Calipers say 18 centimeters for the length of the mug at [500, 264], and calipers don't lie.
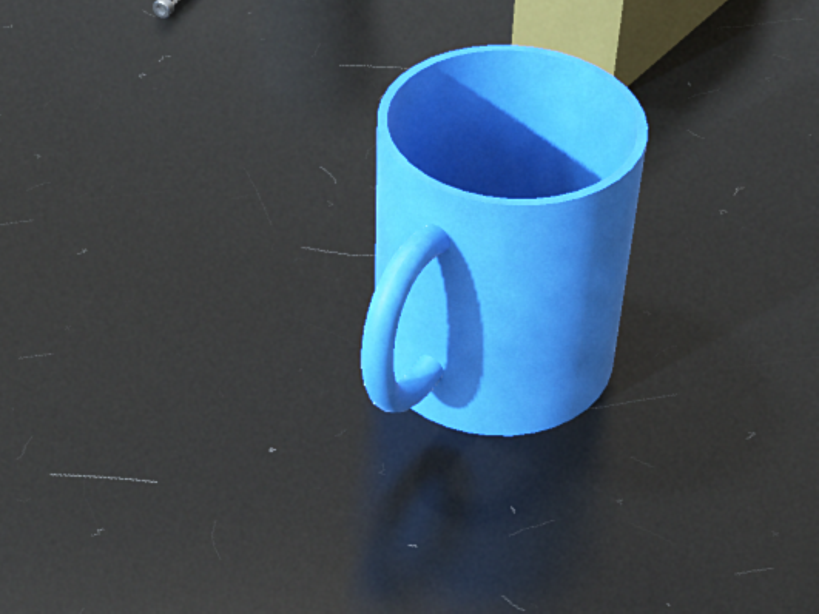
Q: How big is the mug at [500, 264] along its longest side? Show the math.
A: Actual span = 18.0 cm (as stated)
Answer: 18.0 cm
